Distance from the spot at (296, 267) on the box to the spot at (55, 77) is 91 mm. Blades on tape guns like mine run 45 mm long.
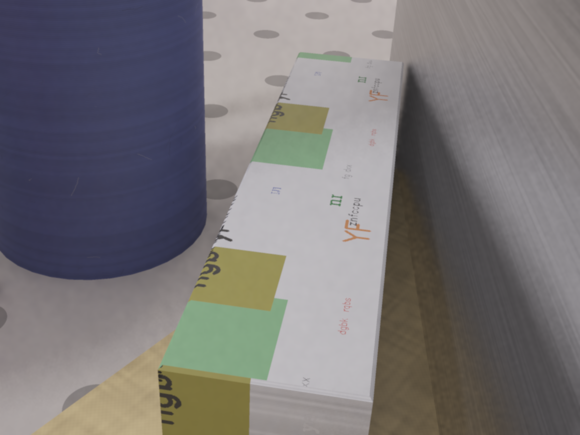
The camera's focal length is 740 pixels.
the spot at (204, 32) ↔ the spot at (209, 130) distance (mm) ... 143
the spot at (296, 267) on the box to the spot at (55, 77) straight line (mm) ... 91
